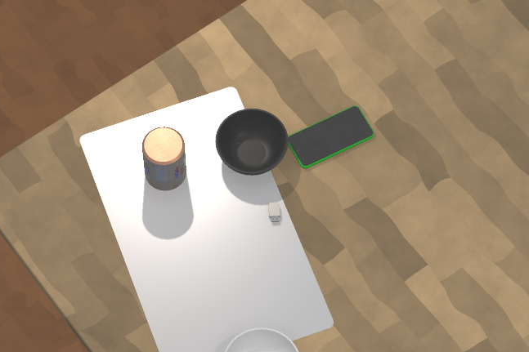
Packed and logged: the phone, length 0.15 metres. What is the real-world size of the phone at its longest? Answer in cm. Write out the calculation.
Actual size = 15.0 cm (your figure)
Answer: 15.0 cm
